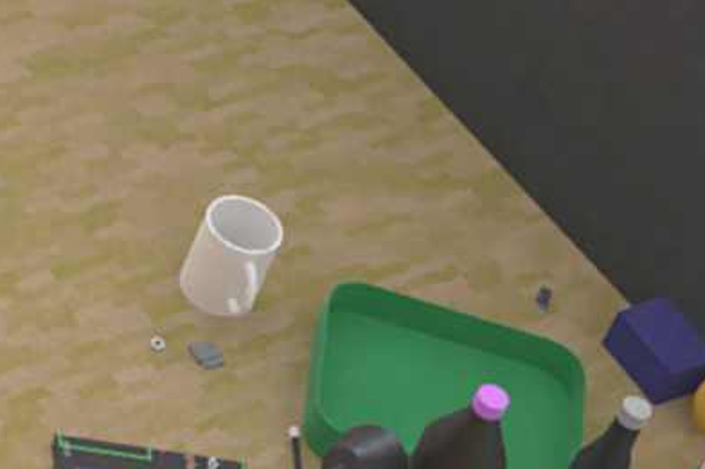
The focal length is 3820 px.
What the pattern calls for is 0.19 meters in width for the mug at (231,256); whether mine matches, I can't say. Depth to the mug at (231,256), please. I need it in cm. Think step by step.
Real size ≈ 8.0 cm
Endpoints: (194, 240), (265, 271)
Size in the image = √((265 - 194)² + (271 - 240)²) = 77 px
Distance = focal length · real size / size in the image = 3820 · 8.0 / 77 = 396.9 cm
